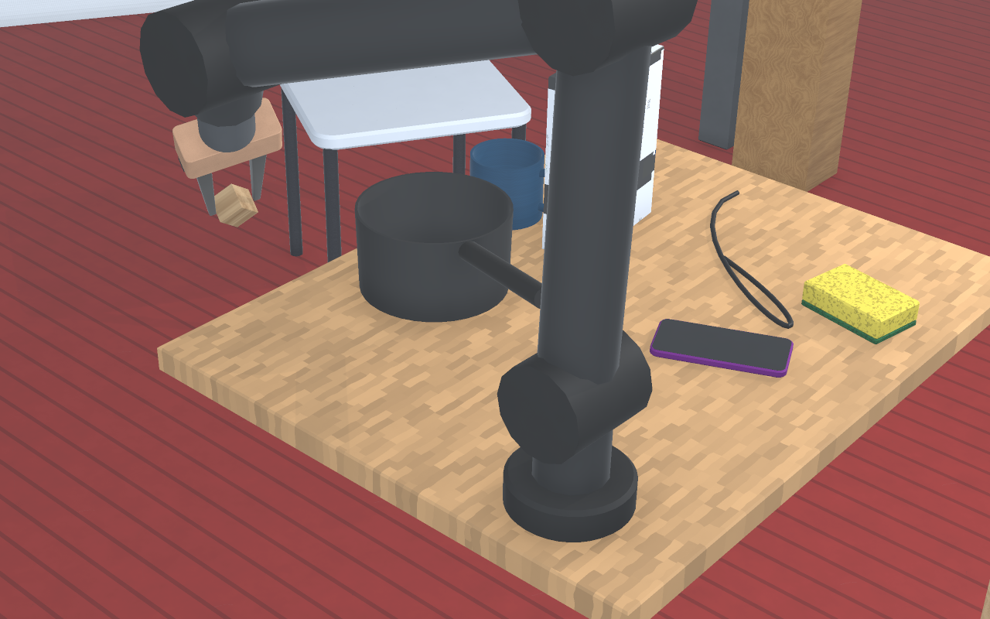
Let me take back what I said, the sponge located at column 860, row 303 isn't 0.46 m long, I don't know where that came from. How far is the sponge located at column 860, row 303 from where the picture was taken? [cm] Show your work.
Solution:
Physical size ≈ 11.5 cm
Edge pixels: (810, 278), (908, 328)
Size in pixels = sqrt((908 - 810)^2 + (328 - 278)^2) = 110 px
Focal length ≈ 1560 px
Distance from the camera = focal length * physical size / size in pixels = 1560 * 11.5 / 110 = 163.1 cm
